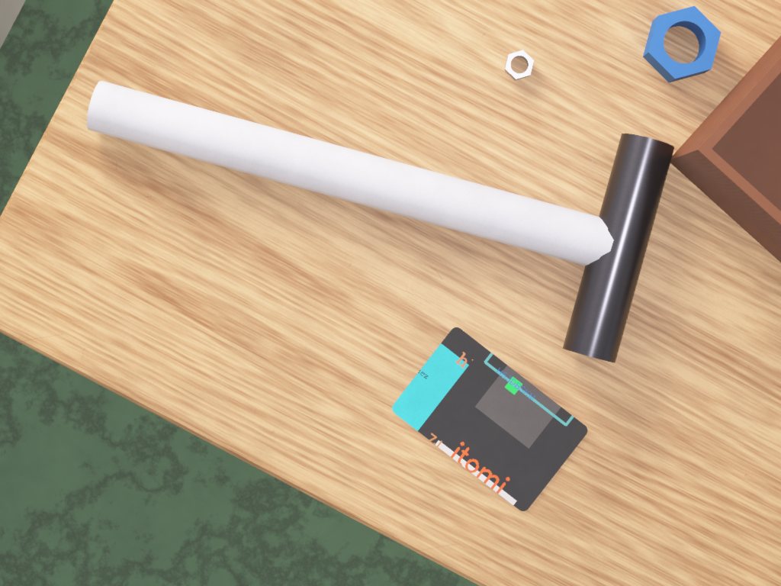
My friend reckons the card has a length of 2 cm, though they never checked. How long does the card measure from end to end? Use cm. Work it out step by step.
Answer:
Depth ≈ 77.6 cm
Opposite edges: (423, 367), (556, 471)
Size in the image = √((556 − 423)² + (471 − 367)²) = 169 px
Focal length ≈ 1540 px
Real size = depth × size in the image ÷ focal length = 77.6 × 169 ÷ 1540 = 8.5 cm
